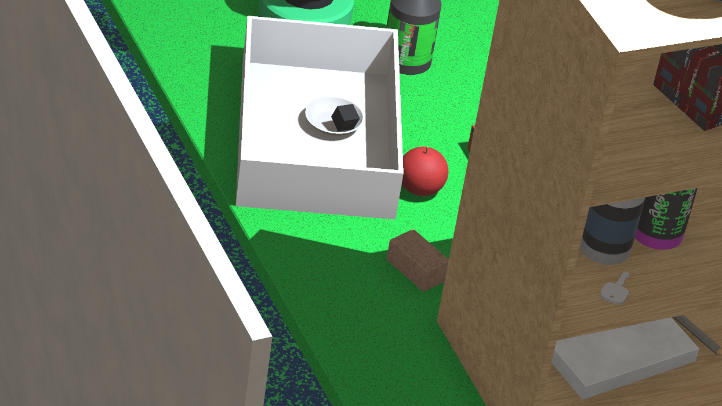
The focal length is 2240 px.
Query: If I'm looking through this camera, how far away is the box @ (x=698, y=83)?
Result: 2.35 meters
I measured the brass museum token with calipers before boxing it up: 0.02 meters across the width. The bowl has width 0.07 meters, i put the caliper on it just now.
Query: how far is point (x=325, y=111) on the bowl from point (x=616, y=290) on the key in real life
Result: 0.58 meters
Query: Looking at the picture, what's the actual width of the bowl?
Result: 0.07 meters
